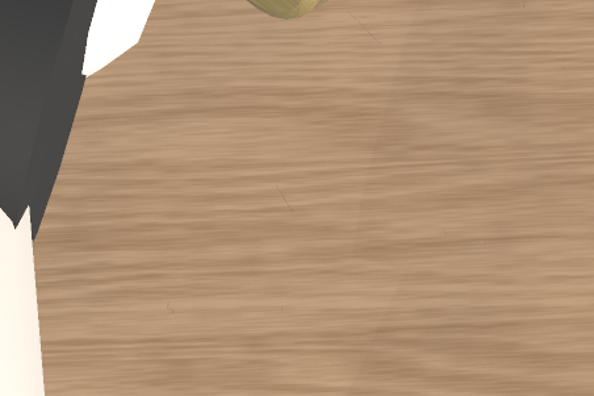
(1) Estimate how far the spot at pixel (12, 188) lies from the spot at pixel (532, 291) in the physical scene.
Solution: 21.8 inches
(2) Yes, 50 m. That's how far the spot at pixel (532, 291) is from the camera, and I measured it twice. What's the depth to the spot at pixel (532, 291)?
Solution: About 49.6 inches, going by the photo. Is 50 m a typo?
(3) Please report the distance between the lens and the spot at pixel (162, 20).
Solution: 50.2 inches
